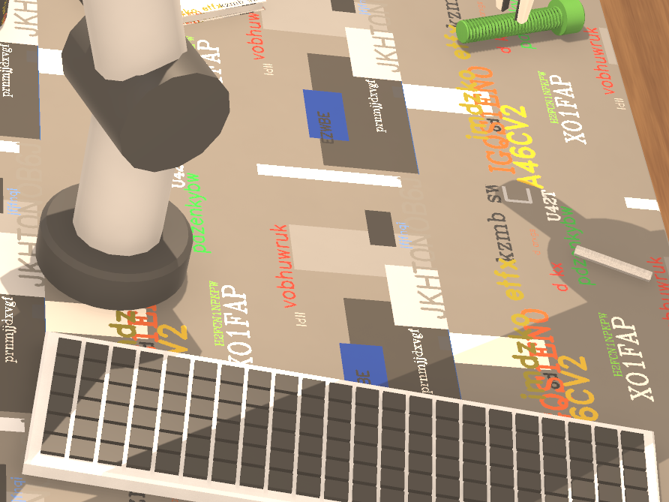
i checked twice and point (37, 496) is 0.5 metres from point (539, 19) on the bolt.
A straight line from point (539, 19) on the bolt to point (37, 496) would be 0.5 metres long.
